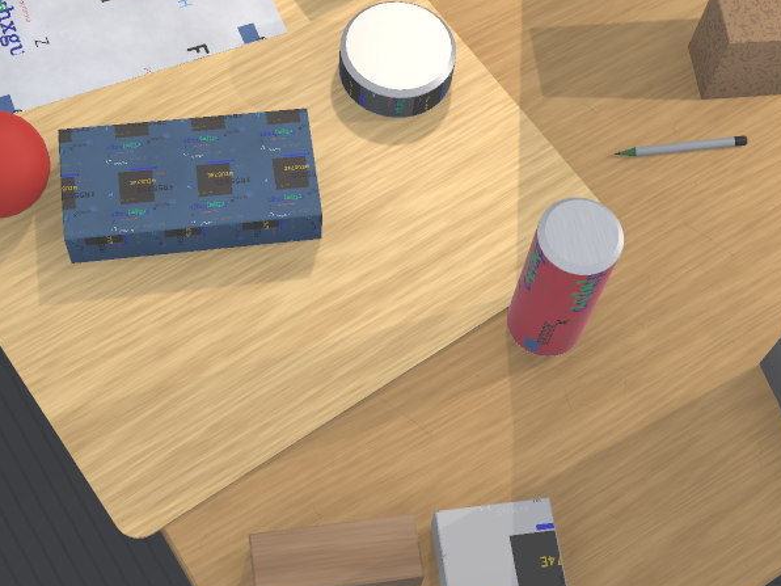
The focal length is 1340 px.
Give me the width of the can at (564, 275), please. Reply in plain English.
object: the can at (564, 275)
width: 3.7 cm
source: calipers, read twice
3.7 cm
